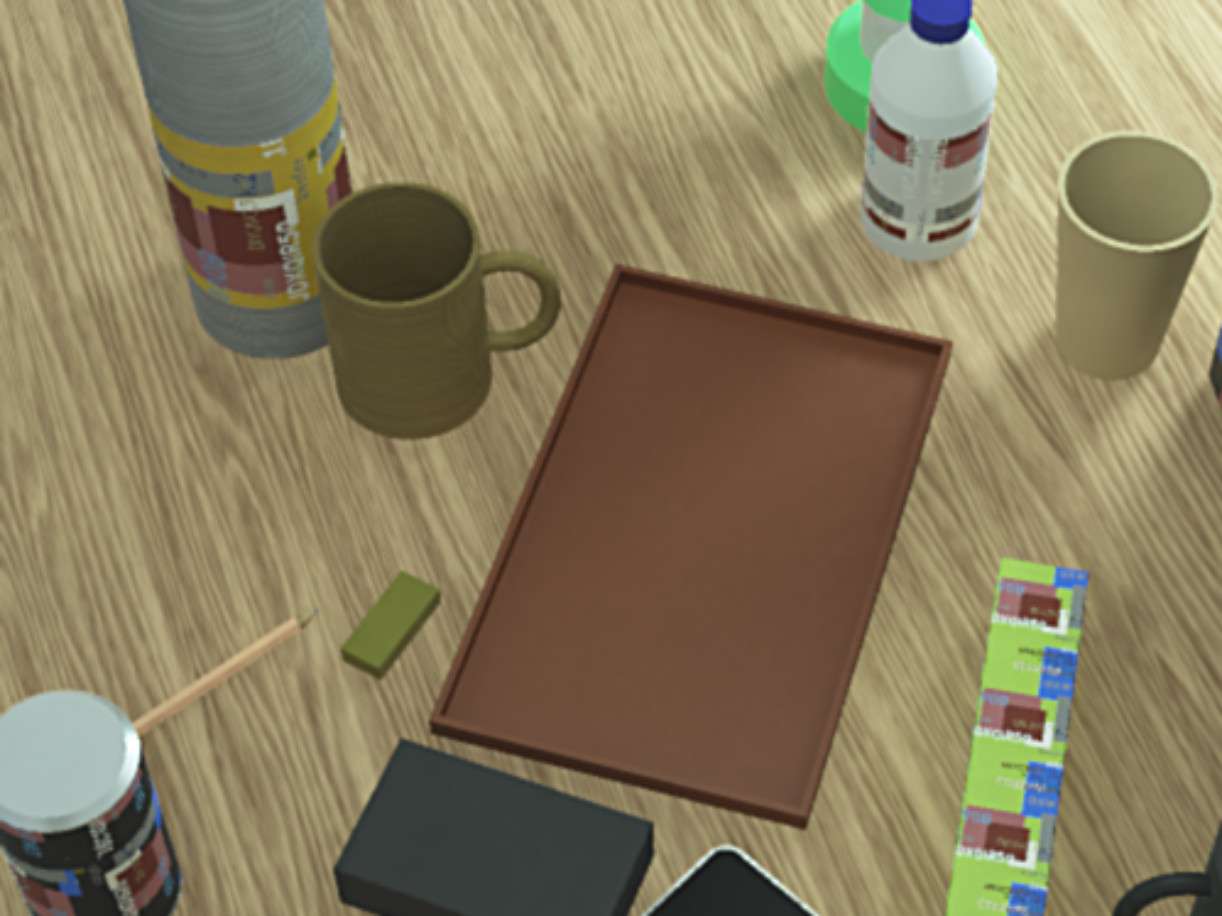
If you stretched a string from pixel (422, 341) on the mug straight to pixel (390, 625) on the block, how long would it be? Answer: 0.4 ft
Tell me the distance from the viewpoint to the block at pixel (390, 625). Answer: 4.1 ft
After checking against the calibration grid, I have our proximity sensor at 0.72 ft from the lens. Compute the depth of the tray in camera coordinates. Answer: 4.3 ft
